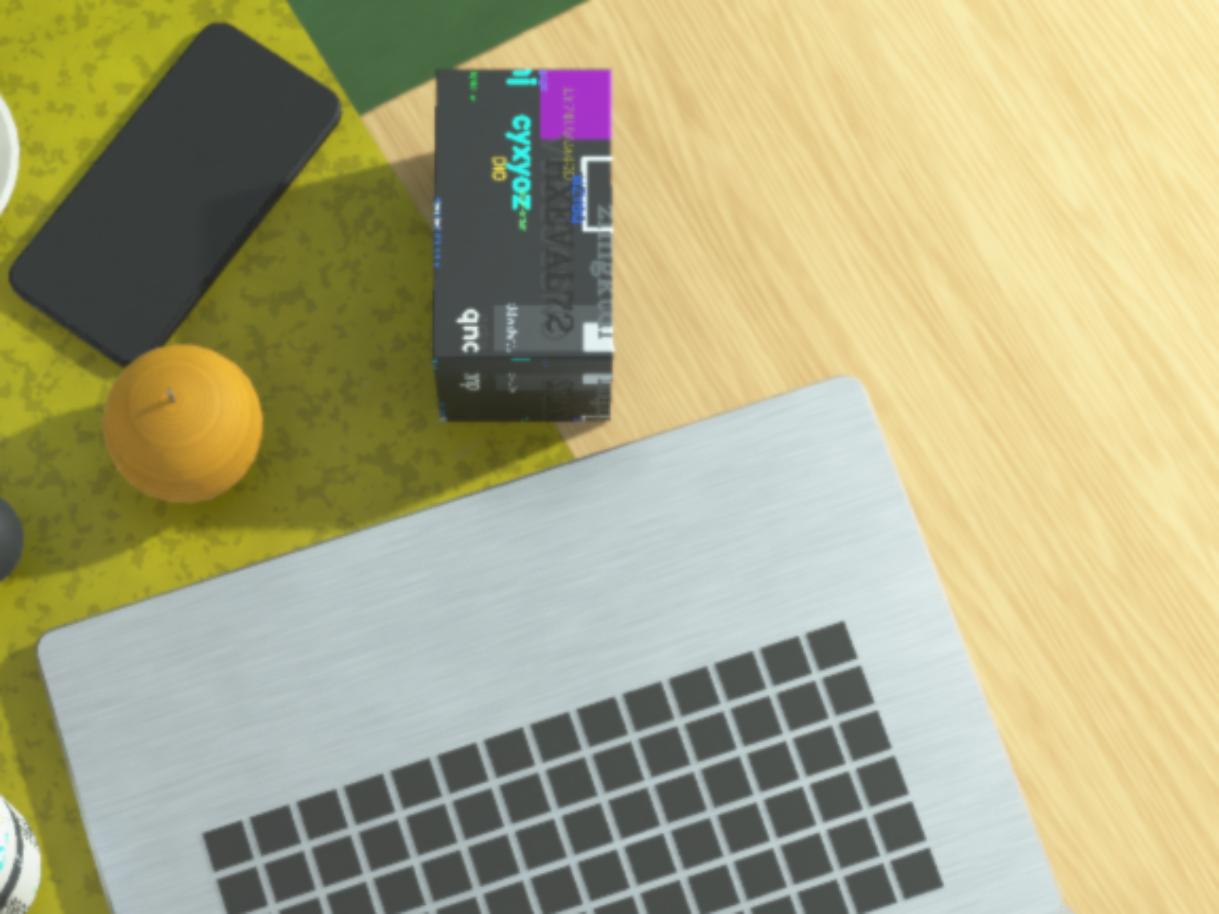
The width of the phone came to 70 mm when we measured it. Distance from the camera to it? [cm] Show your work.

True span ≈ 7.0 cm (given)
Opposite edges: (110, 142), (240, 244)
Apparent span = √((240 − 110)² + (244 − 142)²) = 165 px
Focal length ≈ 2730 px
Depth = focal length × true span ÷ apparent span = 2730 × 7.0 ÷ 165 = 115.8 cm
